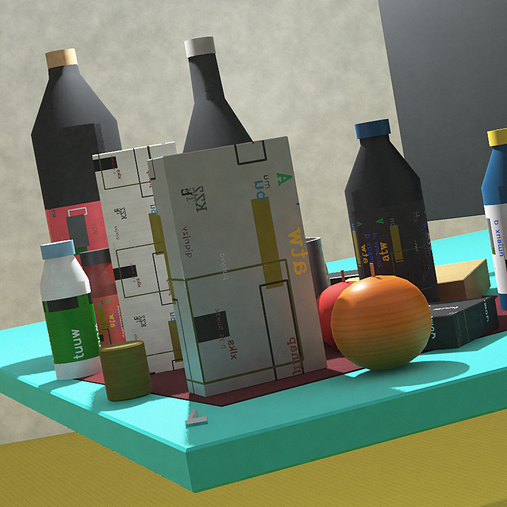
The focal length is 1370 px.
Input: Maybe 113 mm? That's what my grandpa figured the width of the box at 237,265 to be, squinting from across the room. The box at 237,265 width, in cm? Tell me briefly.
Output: The true width of the box at 237,265 is 10.7 centimeters.
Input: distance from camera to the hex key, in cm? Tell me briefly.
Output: The range from the camera to the hex key is 91.6 centimeters.
